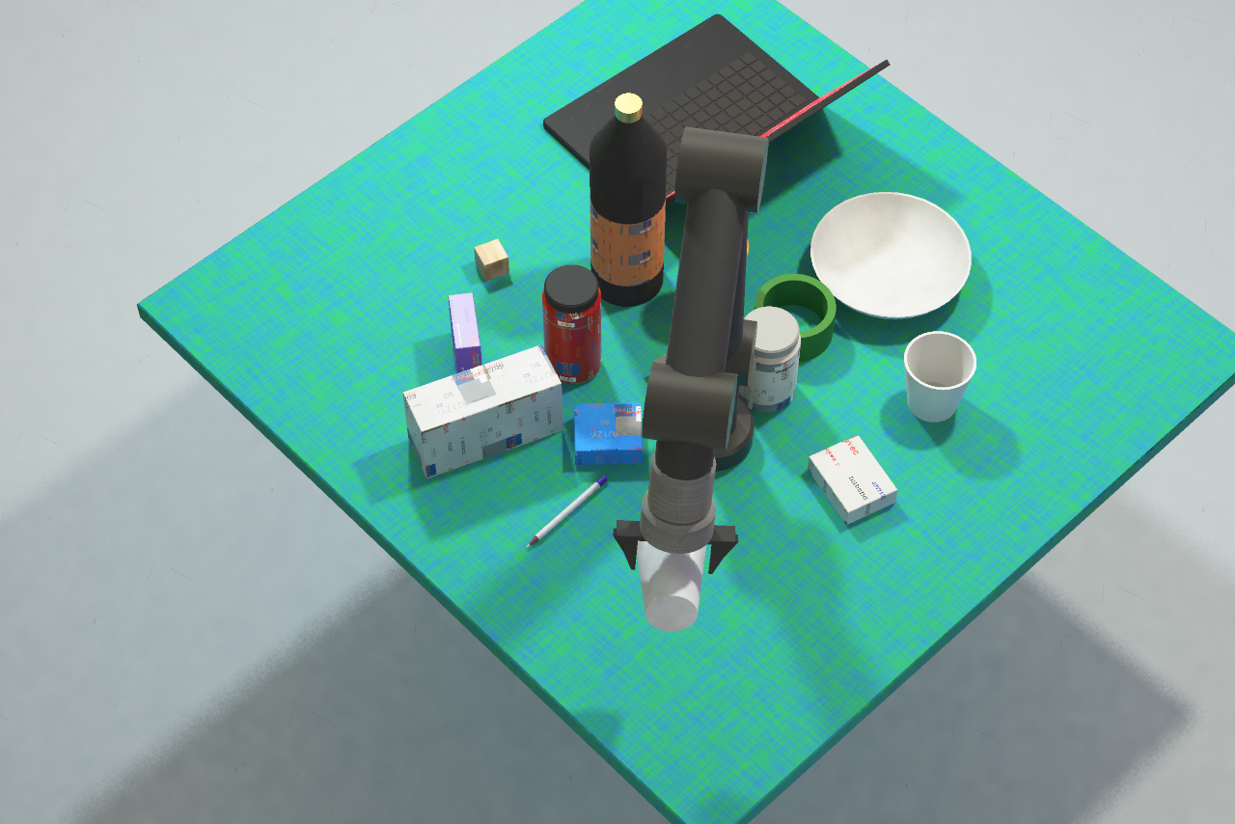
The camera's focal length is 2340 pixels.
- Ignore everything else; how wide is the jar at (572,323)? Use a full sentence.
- The span of the jar at (572,323) from edge to edge is 0.06 meters.
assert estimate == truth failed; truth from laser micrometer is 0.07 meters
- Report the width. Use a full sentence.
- The width of the jar at (572,323) is 0.07 meters.
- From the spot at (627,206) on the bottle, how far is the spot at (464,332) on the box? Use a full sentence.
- The segment joining the spot at (627,206) on the bottle and the spot at (464,332) on the box has a length of 0.26 meters.
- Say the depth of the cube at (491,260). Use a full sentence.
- The z-distance from the camera to the cube at (491,260) is 3.04 meters.
